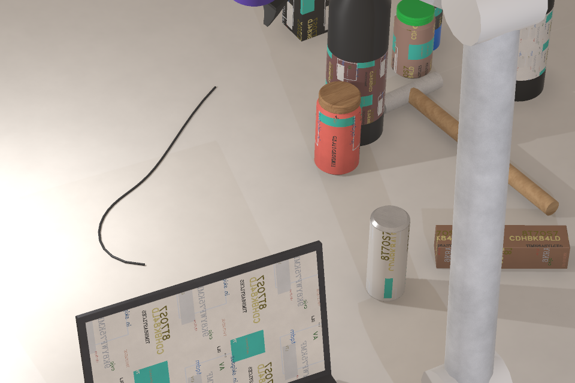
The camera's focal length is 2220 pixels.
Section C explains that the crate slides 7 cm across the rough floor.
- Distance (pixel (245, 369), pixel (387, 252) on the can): 27 cm.
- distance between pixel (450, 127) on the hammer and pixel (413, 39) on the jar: 16 cm.
